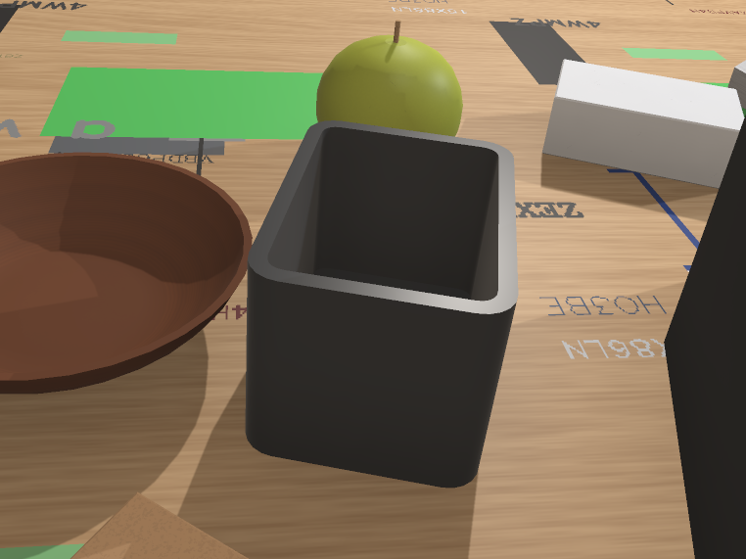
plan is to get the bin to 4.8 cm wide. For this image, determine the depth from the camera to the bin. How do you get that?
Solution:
True span ~ 7.0 cm
Edge pixels: (247, 274), (511, 323)
Span in pixels = sqrt((511 - 247)**2 + (323 - 274)**2) = 269 px
Focal length ~ 810 px
Distance = focal length * true span / span in pixels = 810 * 7.0 / 269 = 21.1 cm
